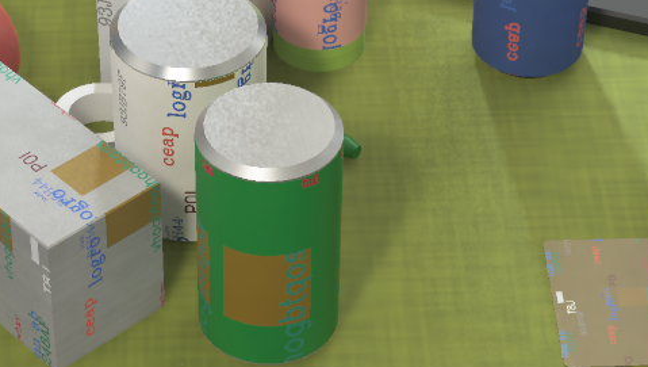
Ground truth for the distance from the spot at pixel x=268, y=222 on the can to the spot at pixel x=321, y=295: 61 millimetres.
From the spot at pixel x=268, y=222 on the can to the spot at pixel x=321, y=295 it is 61 millimetres.
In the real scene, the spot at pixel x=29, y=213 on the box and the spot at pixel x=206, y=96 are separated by 101 millimetres, point to point.
